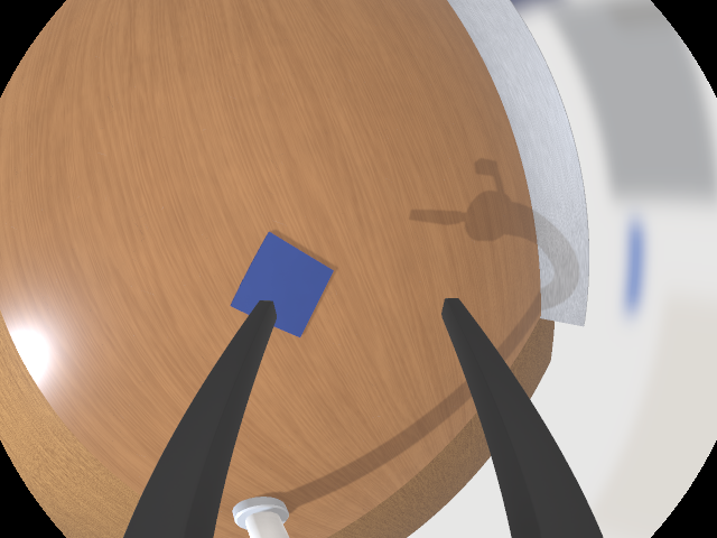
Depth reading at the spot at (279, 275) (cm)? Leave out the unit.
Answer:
24.2
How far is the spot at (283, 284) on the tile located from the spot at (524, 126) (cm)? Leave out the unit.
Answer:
71.2
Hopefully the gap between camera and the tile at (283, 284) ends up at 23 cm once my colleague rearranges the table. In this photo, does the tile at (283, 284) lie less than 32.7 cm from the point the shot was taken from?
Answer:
yes
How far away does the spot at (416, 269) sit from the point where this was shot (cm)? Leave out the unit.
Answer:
34.7
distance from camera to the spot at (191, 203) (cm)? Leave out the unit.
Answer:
19.4
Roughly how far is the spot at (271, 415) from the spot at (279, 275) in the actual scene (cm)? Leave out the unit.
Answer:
17.1
